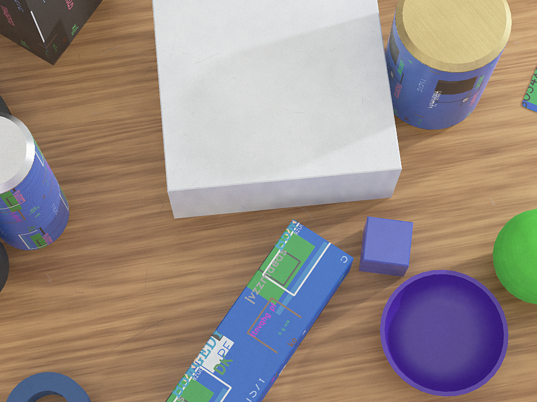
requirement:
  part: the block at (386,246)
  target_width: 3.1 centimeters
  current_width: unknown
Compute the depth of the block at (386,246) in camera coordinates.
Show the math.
Real size ~ 3.2 cm
Opposite edges: (362, 243), (410, 249)
Size in pixels = sqrt((410 - 362)**2 + (249 - 243)**2) = 48 px
Focal length ~ 1130 px
Depth = focal length * real size / size in pixels = 1130 * 3.2 / 48 = 75.3 cm
